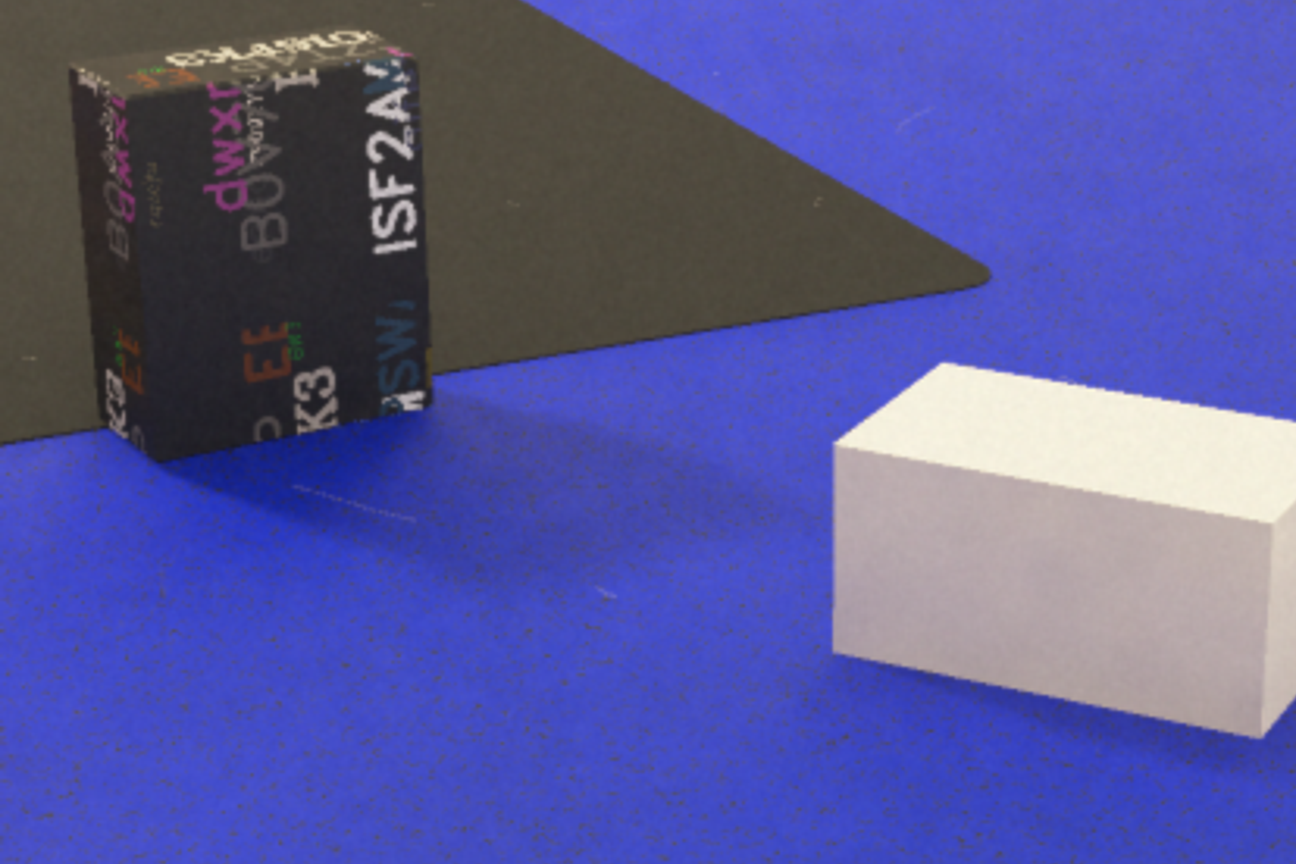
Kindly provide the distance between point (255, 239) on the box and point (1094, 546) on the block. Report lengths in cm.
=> 21.9 centimeters
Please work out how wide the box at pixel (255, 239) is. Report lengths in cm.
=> 7.4 centimeters
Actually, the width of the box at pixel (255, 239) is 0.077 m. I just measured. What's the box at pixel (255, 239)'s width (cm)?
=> 7.7 centimeters
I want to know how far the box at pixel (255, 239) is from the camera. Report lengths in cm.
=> 78.7 centimeters
